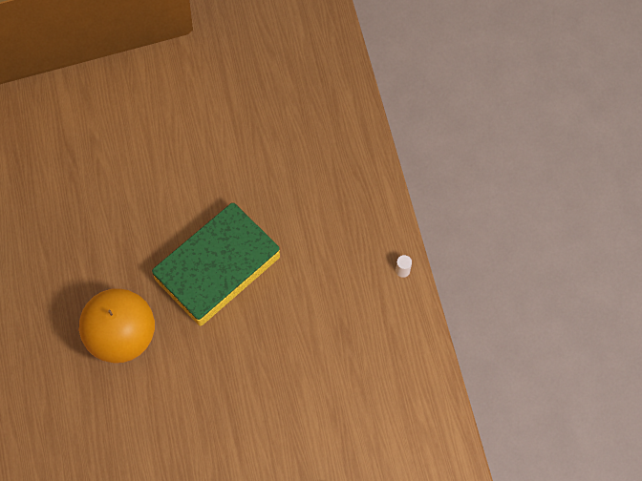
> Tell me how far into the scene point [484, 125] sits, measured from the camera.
I'd estimate 204.7 cm.
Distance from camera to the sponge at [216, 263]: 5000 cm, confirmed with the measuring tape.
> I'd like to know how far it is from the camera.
I think there's been a mix-up: it looks like 116 cm, not 5000 cm.
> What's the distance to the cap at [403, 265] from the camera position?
Its depth is about 116.1 cm.
